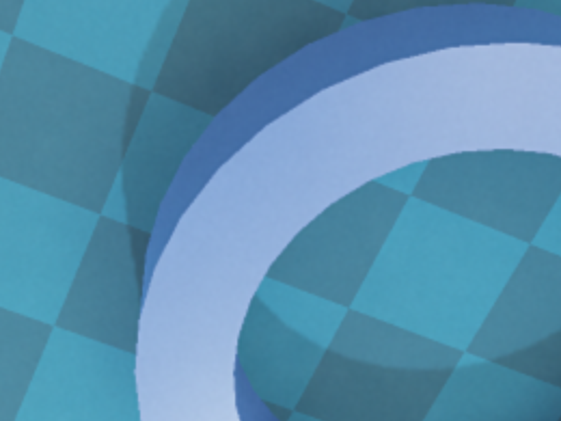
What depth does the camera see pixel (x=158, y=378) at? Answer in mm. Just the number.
168
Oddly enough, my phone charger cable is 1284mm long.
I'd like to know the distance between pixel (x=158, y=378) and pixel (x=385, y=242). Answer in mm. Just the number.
47
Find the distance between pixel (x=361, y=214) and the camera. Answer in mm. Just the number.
186
